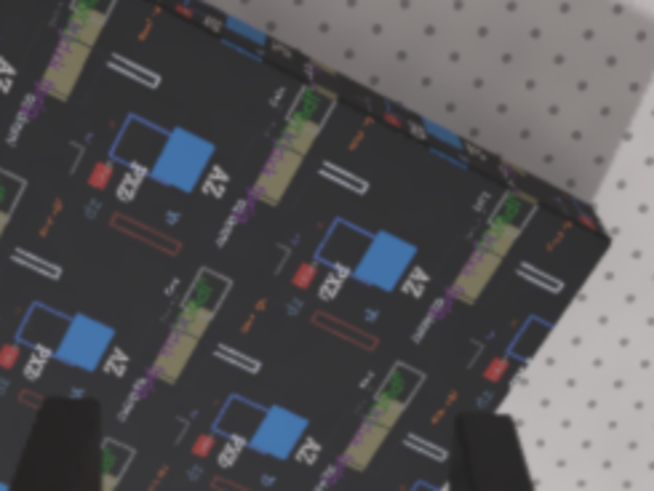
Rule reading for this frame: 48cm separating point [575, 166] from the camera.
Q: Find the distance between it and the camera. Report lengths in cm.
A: 48 centimeters
